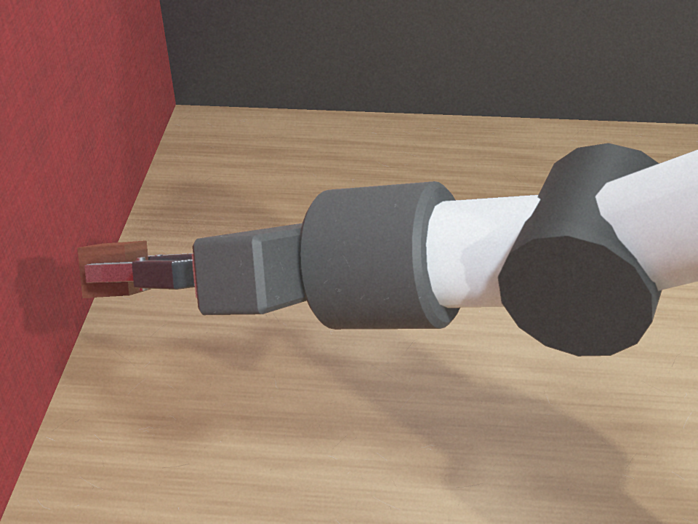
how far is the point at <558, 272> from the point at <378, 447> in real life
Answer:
28.2 cm
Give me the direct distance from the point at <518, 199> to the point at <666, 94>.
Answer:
55 cm
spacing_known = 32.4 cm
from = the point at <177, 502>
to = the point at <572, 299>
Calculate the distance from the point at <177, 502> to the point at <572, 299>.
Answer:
32.4 cm
